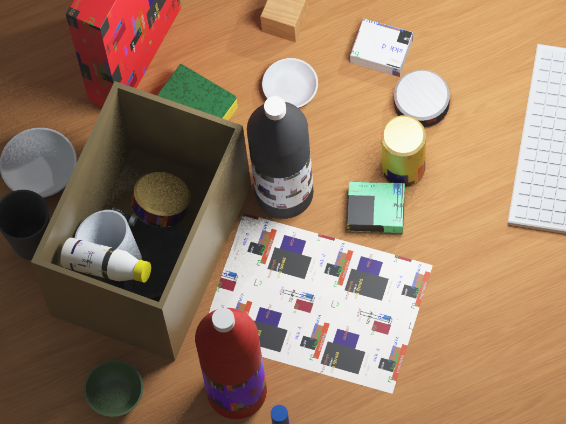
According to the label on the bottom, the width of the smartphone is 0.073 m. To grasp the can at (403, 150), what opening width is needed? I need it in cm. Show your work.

Distance ≈ 386.3 cm
Edges: (381, 150), (425, 150)
Apparent span = 425 - 381 = 44 px
Focal length ≈ 2630 px
Actual span = distance · apparent span / focal length = 386.3 · 44 / 2630 = 6.5 cm
